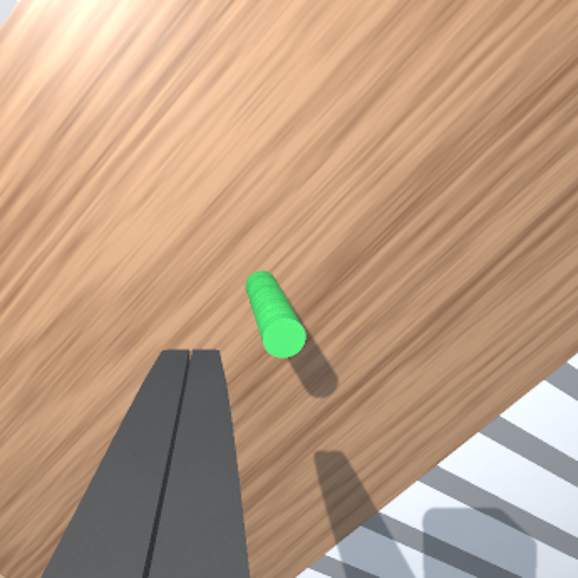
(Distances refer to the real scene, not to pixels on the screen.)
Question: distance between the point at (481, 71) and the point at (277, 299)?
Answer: 170 millimeters

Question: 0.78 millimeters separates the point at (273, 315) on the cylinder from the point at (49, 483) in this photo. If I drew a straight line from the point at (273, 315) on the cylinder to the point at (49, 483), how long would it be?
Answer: It looks closer to 224 millimeters, so I'd double-check that 0.78 millimeters.

